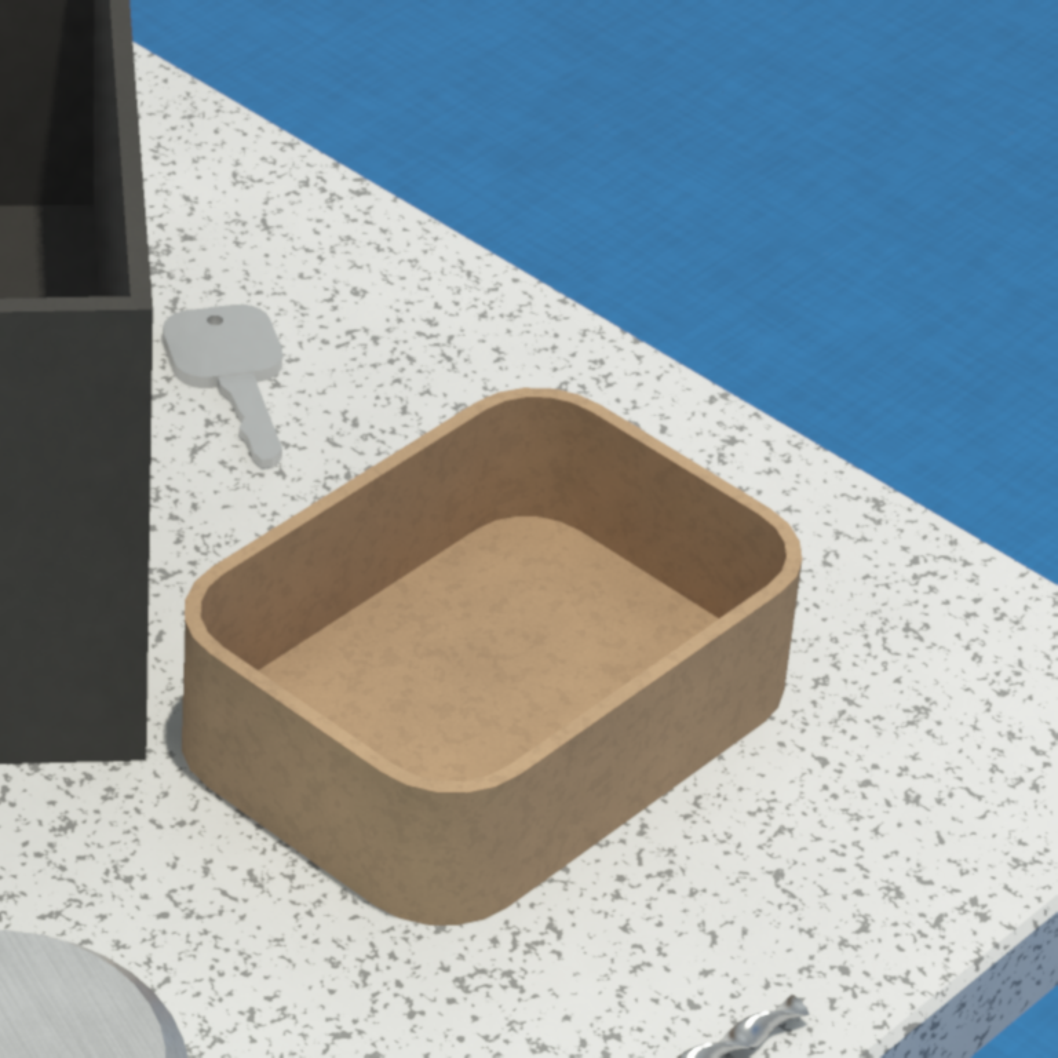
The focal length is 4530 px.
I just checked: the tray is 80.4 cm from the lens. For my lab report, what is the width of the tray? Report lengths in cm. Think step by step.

Distance = 80.4 cm (as stated)
Endpoints: (249, 816), (719, 477)
Size in the image = √((719 − 249)² + (816 − 477)²) = 580 px
Real size = distance × size in the image / focal length = 80.4 × 580 / 4530 = 10.3 cm
